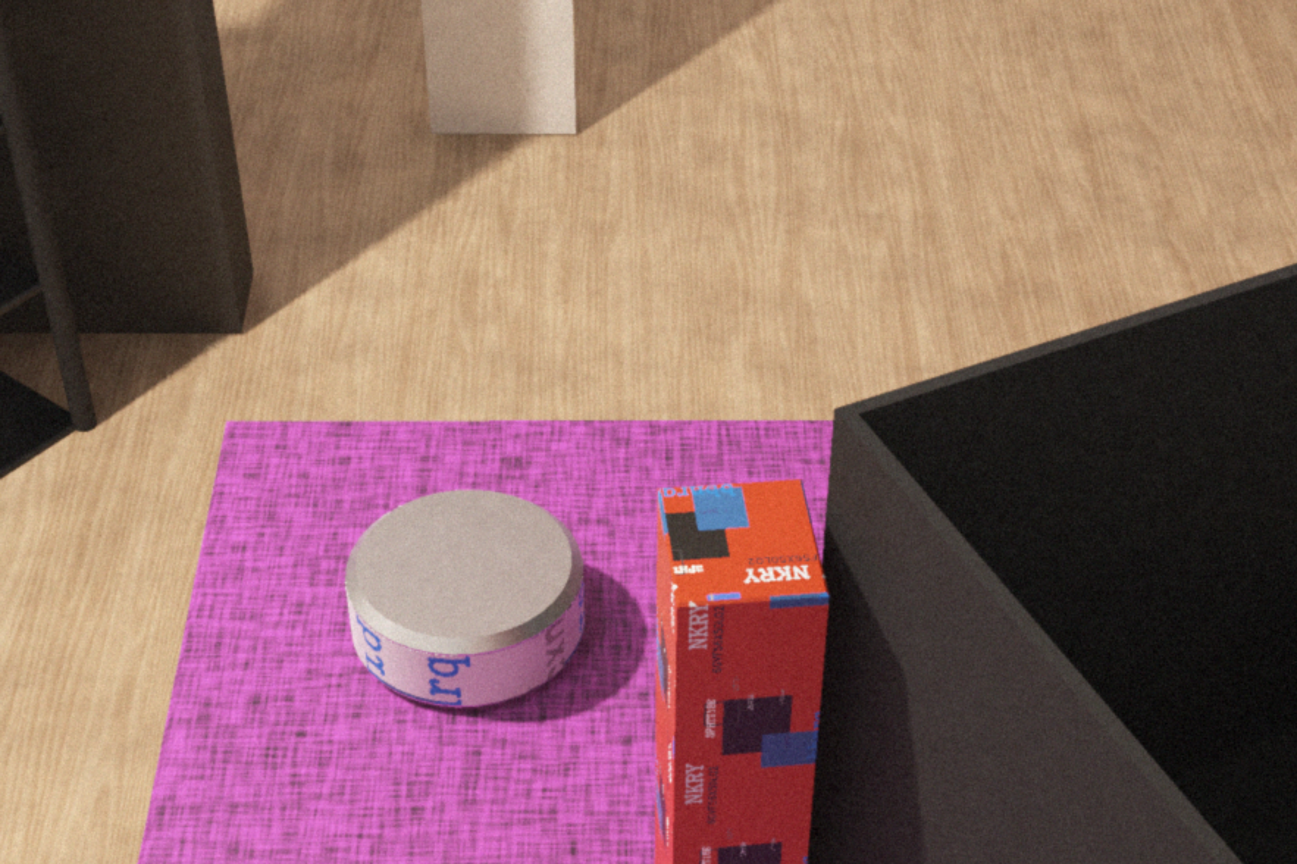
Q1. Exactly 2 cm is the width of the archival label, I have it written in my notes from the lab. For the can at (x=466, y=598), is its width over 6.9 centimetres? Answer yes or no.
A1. Yes

